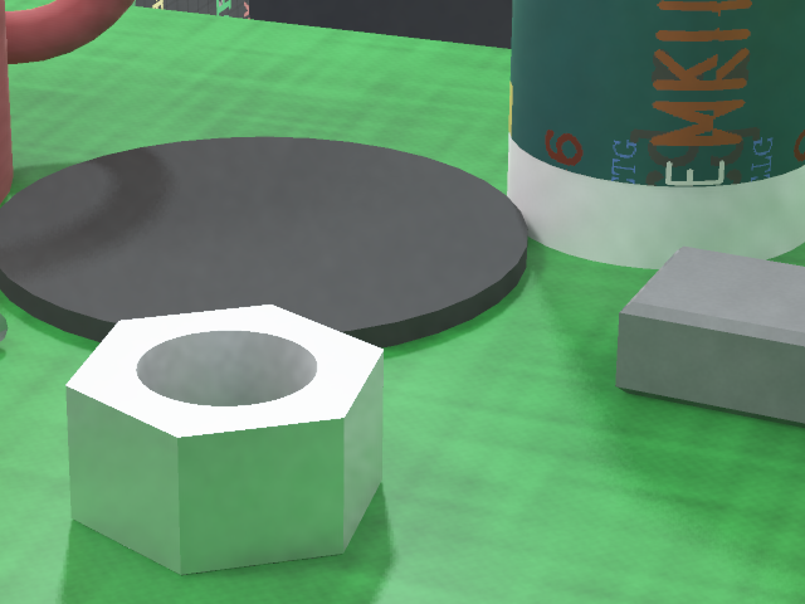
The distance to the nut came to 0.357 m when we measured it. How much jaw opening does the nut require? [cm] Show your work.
Depth ≈ 35.7 cm (your figure)
Endpoints: (68, 446), (381, 433)
Size in pixels = √((381 − 68)² + (446 − 433)²) = 313 px
Focal length ≈ 2550 px
True size = depth × size in pixels / focal length = 35.7 × 313 / 2550 = 4.4 cm
